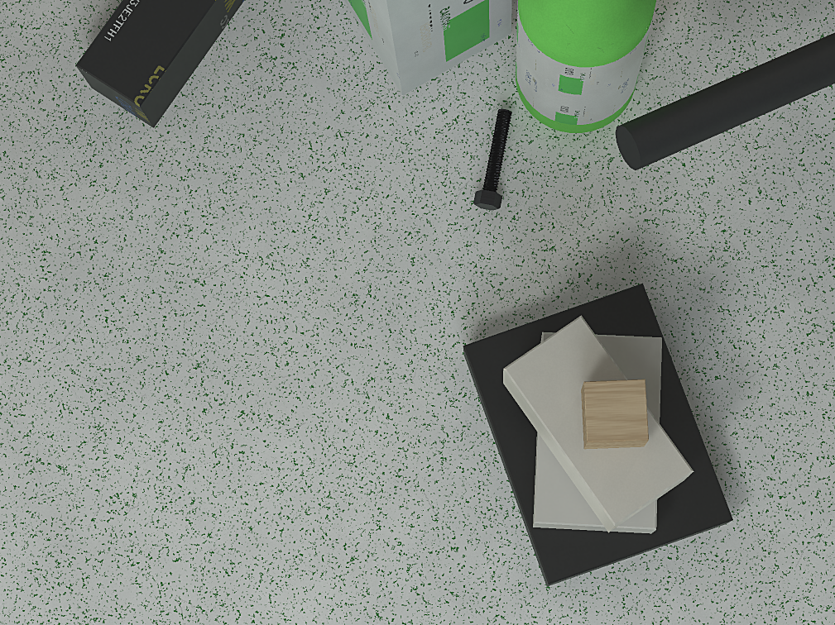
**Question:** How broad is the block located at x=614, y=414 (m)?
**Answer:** 0.028

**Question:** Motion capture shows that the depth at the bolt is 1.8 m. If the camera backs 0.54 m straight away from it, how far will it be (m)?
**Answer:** 2.34

